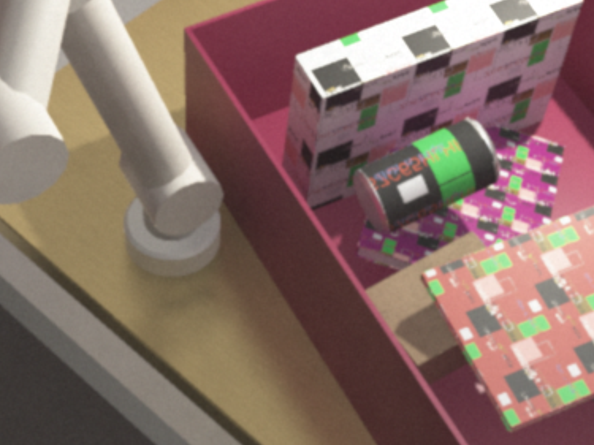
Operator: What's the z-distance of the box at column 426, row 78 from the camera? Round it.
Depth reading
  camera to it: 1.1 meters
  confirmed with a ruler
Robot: 1.1 meters.
